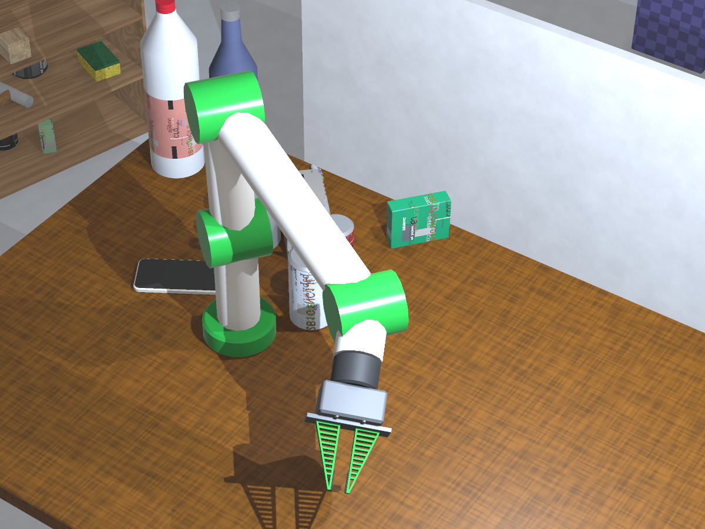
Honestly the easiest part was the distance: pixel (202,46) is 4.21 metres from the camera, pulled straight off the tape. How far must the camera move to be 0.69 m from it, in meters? 3.52 m.
